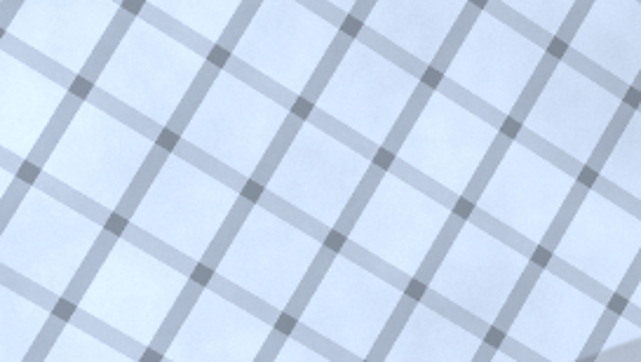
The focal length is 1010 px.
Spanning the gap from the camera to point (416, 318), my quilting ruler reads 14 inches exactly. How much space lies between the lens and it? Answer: 14 inches.
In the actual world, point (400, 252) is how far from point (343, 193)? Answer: 1.1 inches.
